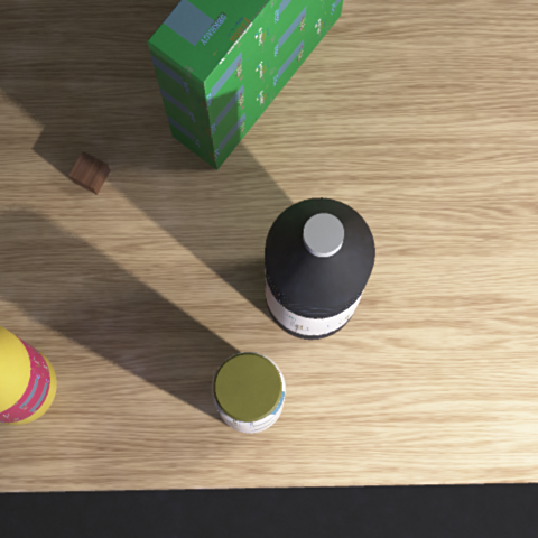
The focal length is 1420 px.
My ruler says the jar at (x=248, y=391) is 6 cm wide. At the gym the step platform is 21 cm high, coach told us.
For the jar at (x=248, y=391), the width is 6 cm.
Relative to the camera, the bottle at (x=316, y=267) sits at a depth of 106 cm.
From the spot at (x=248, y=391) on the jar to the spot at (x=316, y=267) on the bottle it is 16 cm.
